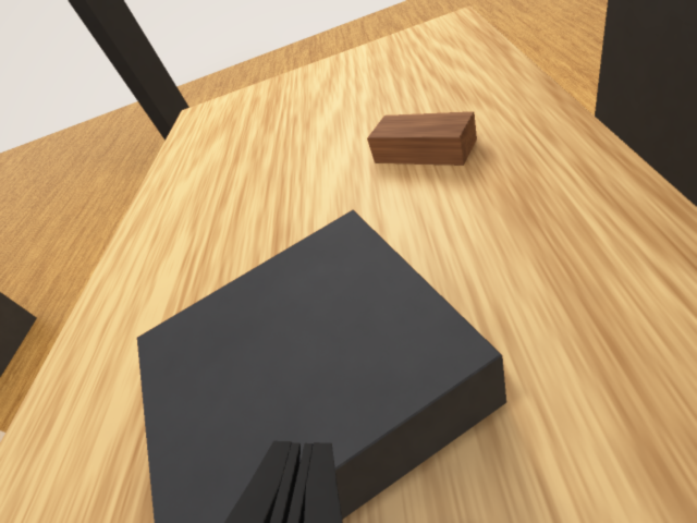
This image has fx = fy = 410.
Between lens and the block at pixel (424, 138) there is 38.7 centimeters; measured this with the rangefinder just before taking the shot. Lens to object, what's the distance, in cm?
38.7 centimeters
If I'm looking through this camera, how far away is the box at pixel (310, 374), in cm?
21.8 centimeters
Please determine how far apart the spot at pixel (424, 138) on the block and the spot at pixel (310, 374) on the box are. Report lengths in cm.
26.1 centimeters
